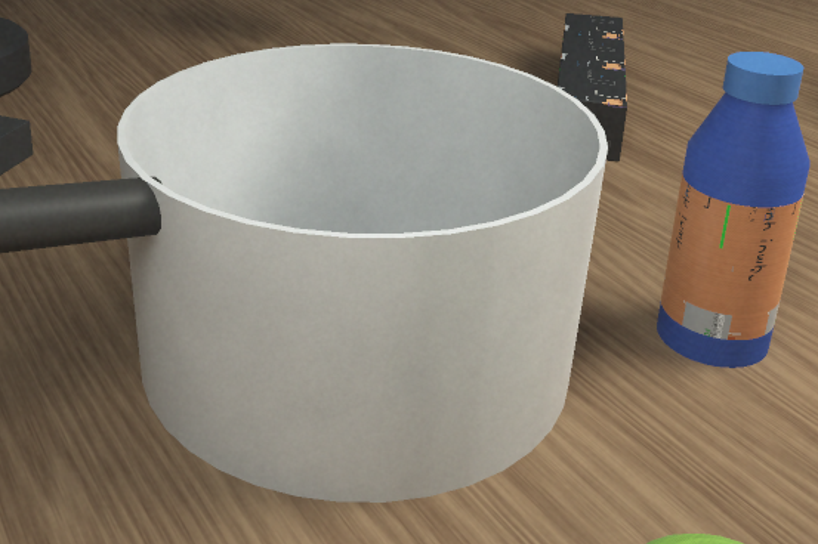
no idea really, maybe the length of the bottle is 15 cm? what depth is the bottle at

43.6 cm.

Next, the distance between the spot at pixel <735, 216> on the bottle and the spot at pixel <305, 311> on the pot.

20.2 cm.

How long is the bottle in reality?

14.3 cm.

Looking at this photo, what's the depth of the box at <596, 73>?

70.3 cm.

